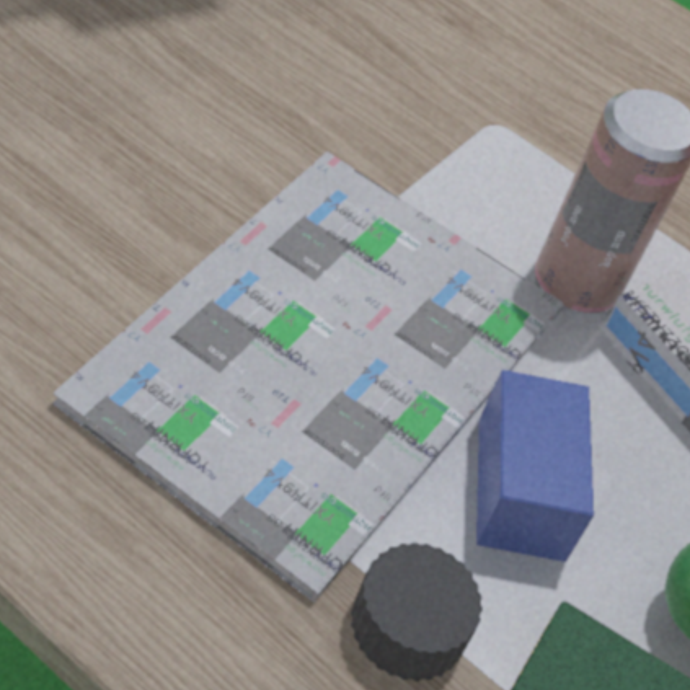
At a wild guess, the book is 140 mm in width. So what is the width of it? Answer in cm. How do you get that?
Depth ≈ 82.4 cm
Edge pixels: (200, 262), (434, 461)
Size in pixels = √((434 − 200)² + (461 − 262)²) = 307 px
Focal length ≈ 1540 px
True size = depth × size in pixels ÷ focal length = 82.4 × 307 ÷ 1540 = 16.4 cm
